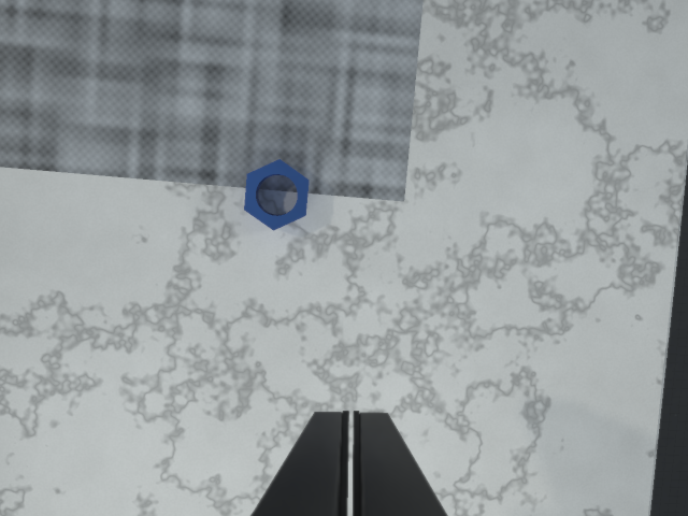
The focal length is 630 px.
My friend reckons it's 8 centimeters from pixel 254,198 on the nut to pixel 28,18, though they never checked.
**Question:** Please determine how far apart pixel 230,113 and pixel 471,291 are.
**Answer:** 9.8 centimeters.

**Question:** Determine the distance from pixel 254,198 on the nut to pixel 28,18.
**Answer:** 8.9 centimeters.

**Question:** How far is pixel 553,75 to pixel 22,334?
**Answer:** 19.3 centimeters.

